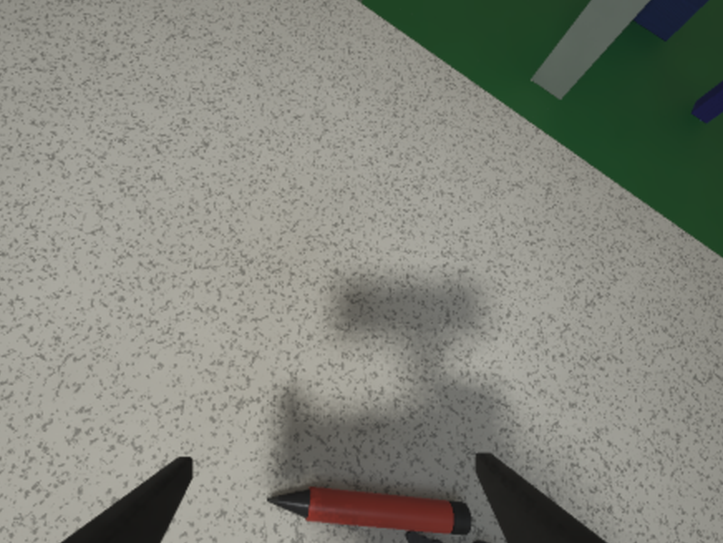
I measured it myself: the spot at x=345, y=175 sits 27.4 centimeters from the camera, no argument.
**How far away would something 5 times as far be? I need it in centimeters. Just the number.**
137

